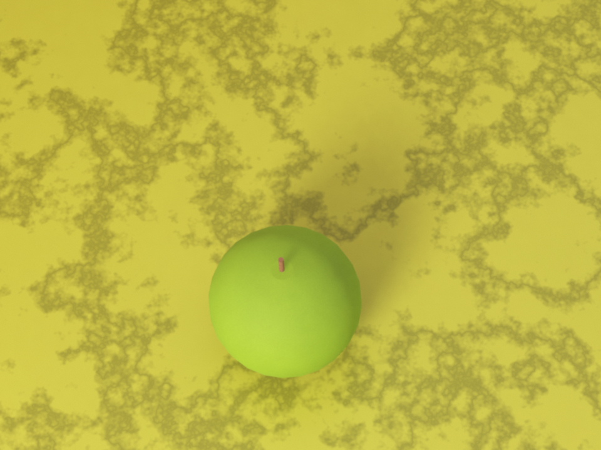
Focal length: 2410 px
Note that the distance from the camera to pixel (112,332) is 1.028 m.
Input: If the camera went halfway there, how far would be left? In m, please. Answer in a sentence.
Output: Going by the figure you gave, it's 0.514 m.
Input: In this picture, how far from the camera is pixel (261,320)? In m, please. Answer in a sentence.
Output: It's 0.97 m away.
